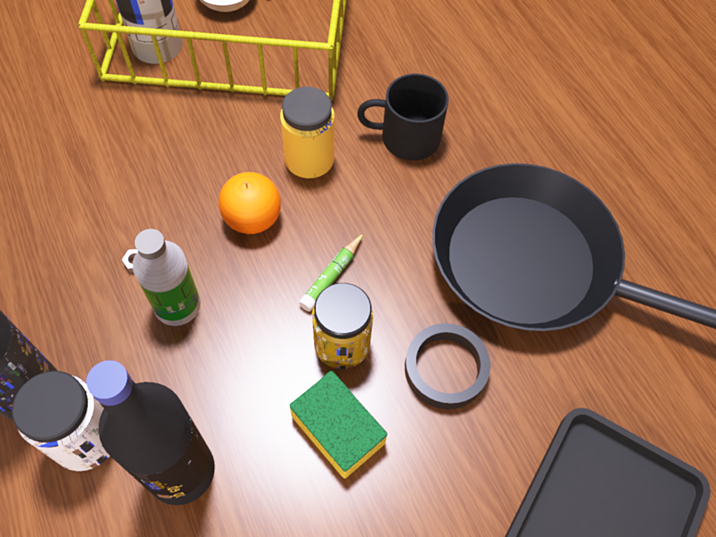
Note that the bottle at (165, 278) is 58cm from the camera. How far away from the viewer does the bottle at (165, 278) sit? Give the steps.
Depth = 58.0 cm (your figure)
No estimate is needed, so the answer is 58.0 cm.
